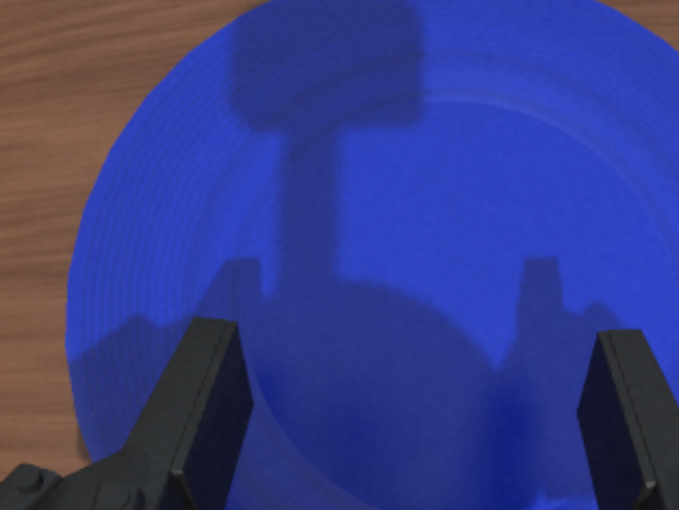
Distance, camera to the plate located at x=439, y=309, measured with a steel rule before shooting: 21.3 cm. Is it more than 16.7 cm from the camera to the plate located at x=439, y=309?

Yes.

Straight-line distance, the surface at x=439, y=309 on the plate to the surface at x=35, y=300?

15.2 cm.

